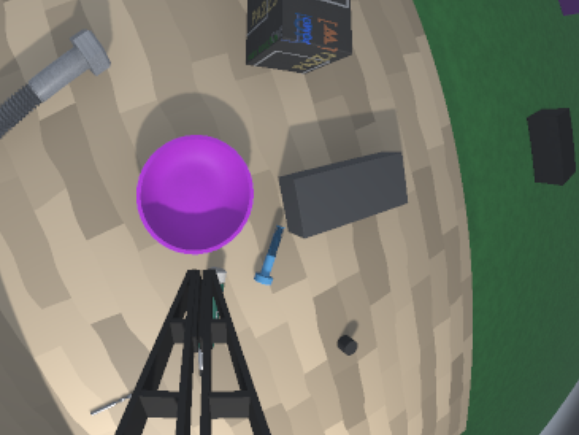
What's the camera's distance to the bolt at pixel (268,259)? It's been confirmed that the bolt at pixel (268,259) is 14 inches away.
14 inches

